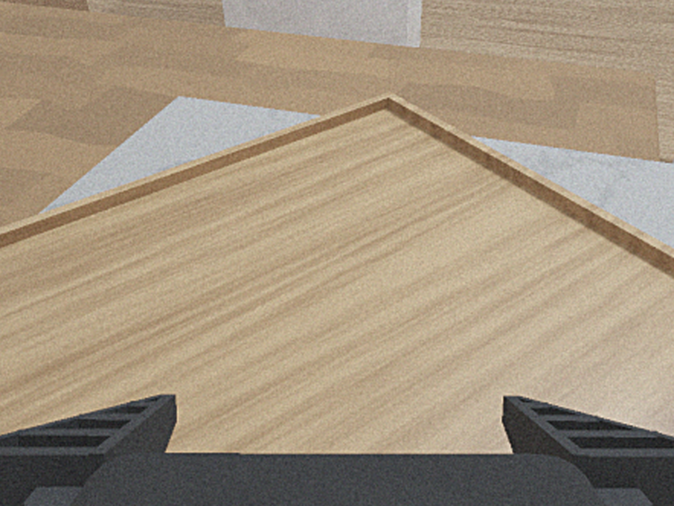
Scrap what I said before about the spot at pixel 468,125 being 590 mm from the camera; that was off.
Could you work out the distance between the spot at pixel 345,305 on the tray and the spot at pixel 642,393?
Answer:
~133 mm
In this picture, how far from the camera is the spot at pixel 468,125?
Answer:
Approximately 443 mm.
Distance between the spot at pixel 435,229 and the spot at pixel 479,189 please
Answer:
Looks like 48 mm.
